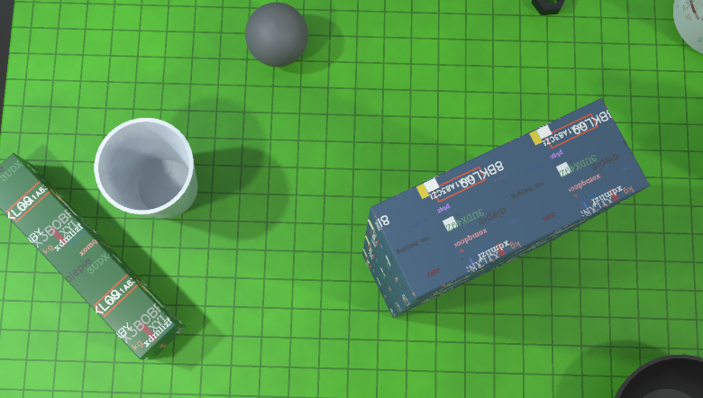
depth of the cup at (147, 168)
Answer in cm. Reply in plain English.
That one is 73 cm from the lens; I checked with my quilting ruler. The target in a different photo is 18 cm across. The range from the camera to the cup at (147, 168) is 73 cm.
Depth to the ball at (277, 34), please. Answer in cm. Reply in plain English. The ball at (277, 34) sits 70 cm from the camera.
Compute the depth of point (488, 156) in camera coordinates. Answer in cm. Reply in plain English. Point (488, 156) sits 50 cm from the camera.
